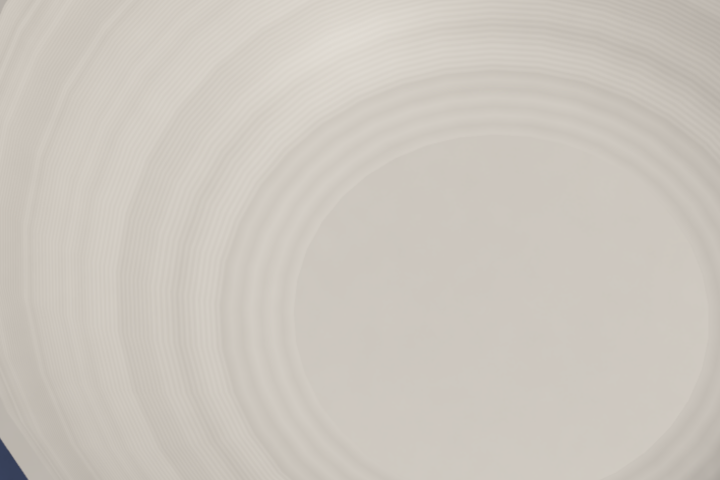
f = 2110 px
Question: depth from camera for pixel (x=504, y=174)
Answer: About 40.2 centimeters

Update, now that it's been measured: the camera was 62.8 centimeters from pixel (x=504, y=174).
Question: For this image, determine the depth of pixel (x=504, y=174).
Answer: 62.8 centimeters

